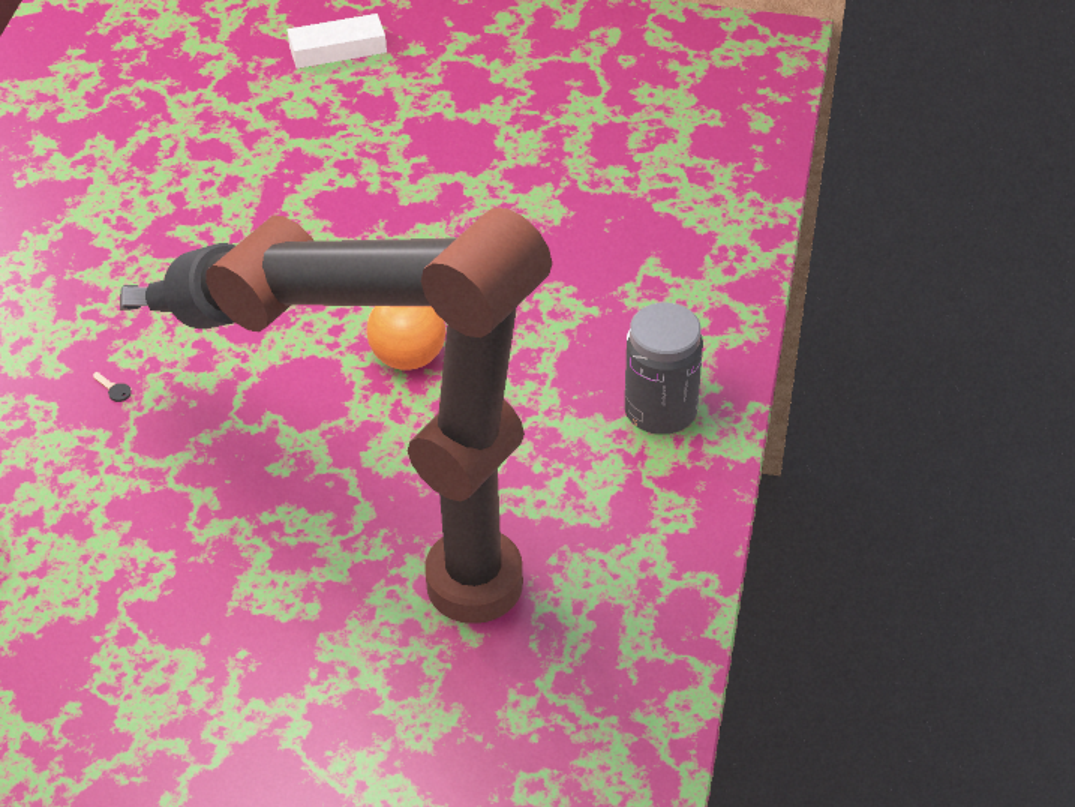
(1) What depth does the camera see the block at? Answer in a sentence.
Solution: The distance from the camera to the block is 2.15 meters.
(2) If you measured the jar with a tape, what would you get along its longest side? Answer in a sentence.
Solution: The overall length of the jar works out to 0.13 meters.
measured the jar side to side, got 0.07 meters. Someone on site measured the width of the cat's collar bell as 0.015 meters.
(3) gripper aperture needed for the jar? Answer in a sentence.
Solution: Width-wise, the jar comes in at 0.07 meters.
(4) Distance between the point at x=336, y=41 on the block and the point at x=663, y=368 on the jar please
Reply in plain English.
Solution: Straight-line distance, the point at x=336, y=41 on the block to the point at x=663, y=368 on the jar: 0.69 meters.
